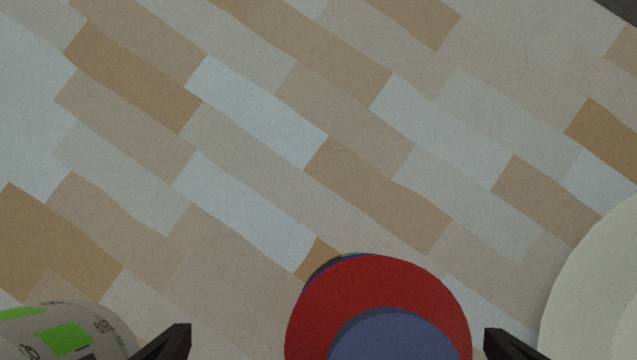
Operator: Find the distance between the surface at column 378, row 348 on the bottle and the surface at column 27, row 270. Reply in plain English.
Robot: The segment joining the surface at column 378, row 348 on the bottle and the surface at column 27, row 270 has a length of 7.6 inches.
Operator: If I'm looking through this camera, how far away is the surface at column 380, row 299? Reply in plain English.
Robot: The camera is separated from the surface at column 380, row 299 by 5.8 inches.
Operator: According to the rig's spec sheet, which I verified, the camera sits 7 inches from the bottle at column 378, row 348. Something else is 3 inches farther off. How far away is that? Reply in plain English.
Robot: That comes to 10 inches.
